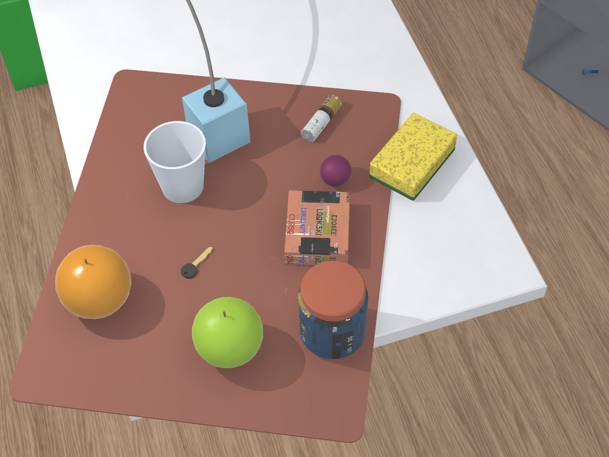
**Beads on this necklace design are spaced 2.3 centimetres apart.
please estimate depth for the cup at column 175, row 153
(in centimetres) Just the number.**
124.6

